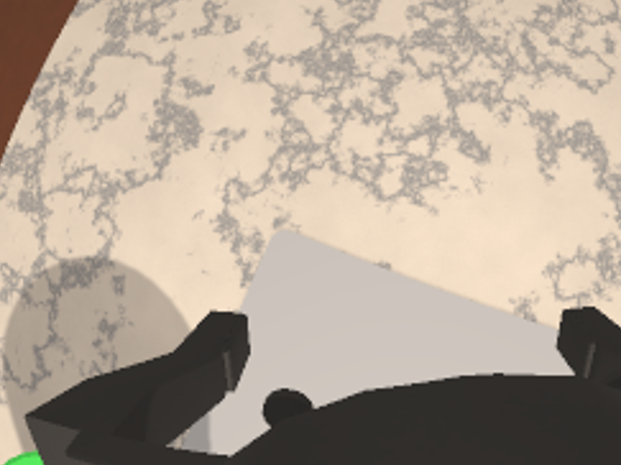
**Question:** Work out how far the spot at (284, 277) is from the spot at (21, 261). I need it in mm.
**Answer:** 212 millimetres

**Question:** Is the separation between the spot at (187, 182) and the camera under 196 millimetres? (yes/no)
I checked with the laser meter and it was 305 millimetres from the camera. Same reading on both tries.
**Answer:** no

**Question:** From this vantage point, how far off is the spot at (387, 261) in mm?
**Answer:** 278 millimetres

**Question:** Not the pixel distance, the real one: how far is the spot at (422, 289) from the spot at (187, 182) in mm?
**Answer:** 161 millimetres

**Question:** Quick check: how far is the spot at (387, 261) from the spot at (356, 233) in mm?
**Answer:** 25 millimetres

